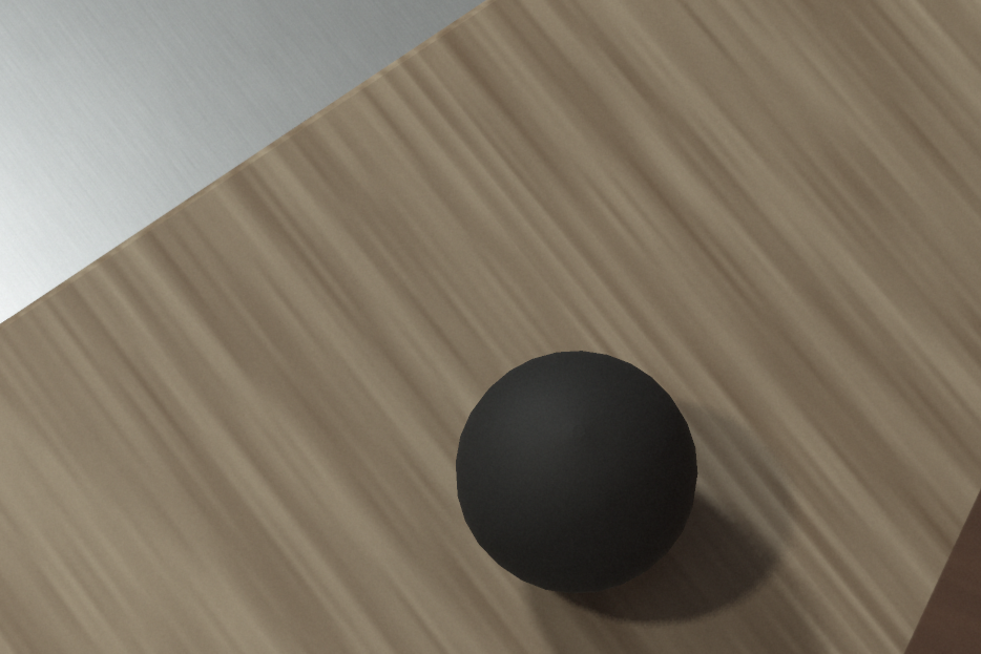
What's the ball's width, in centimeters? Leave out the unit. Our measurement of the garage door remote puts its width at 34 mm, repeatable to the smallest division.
4.2
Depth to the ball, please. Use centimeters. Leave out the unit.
62.4
